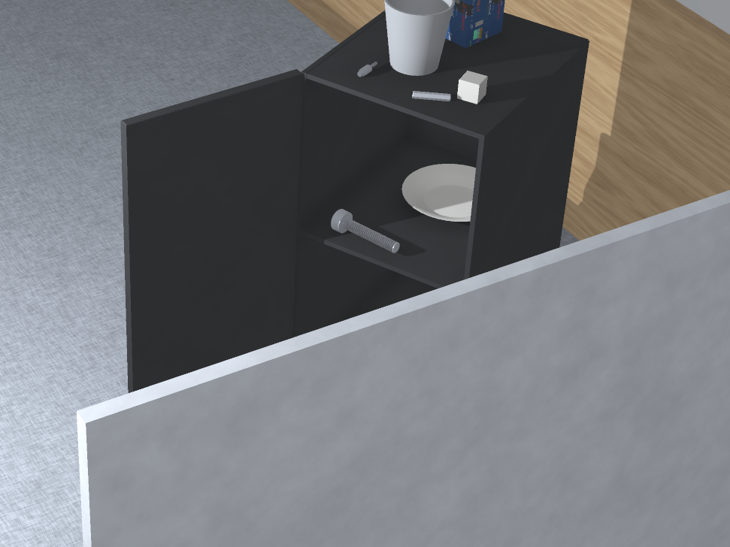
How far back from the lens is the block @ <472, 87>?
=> Roughly 2.26 meters from the viewpoint.
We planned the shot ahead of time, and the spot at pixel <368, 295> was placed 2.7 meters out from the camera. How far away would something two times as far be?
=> That comes to 5.4 meters.
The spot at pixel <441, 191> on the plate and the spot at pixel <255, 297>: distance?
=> Straight line: 0.3 meters.
